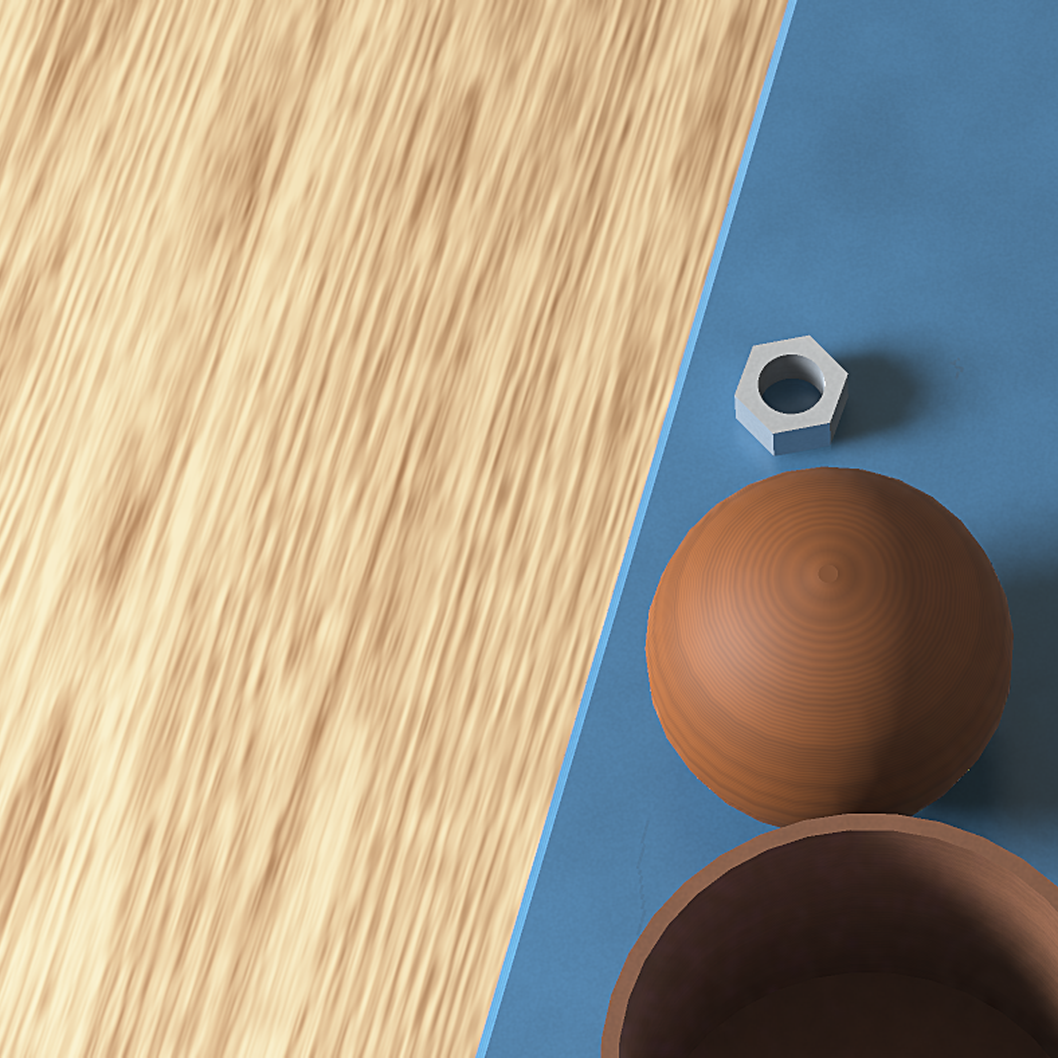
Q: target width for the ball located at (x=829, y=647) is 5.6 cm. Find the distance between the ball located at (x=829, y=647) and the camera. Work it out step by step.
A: Real size ≈ 6.5 cm
Edges: (648, 661), (1011, 628)
Size in the image = sqrt((1011 - 648)^2 + (661 - 628)^2) = 364 px
Focal length ≈ 4710 px
Depth = focal length * real size / size in the image = 4710 * 6.5 / 364 = 84.1 cm
